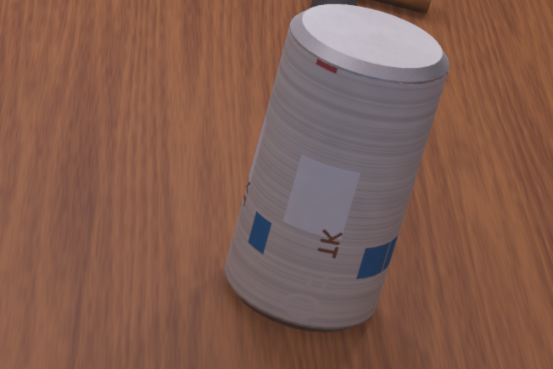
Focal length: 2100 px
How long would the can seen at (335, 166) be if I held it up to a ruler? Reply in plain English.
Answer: around 13.4 centimeters
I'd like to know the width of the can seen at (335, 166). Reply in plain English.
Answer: It's about 6.5 centimeters across.
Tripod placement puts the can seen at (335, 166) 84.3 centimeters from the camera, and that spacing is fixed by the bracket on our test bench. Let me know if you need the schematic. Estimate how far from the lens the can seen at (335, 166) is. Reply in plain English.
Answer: The depth is 84.3 centimeters.
